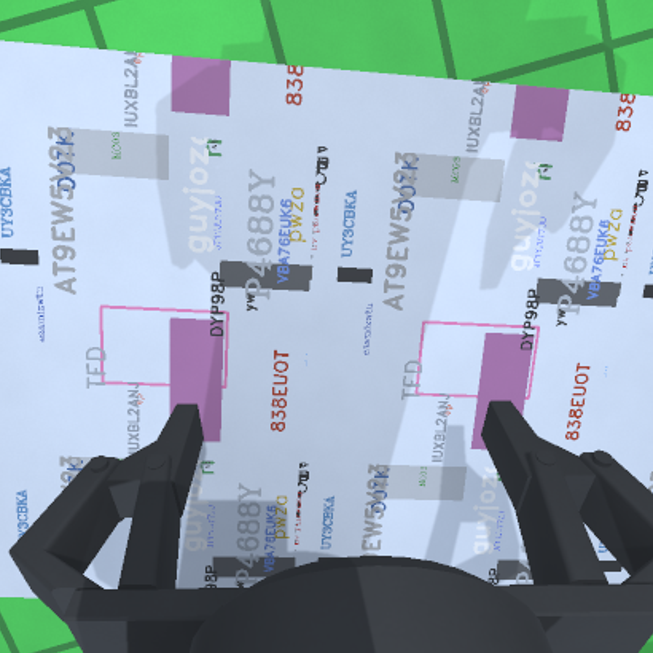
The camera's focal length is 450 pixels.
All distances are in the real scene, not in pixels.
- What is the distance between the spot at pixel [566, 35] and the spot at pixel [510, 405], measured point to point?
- 13 cm.
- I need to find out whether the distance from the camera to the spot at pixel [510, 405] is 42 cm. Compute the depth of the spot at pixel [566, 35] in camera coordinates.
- 16 cm.
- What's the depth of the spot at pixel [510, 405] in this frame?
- 14 cm.
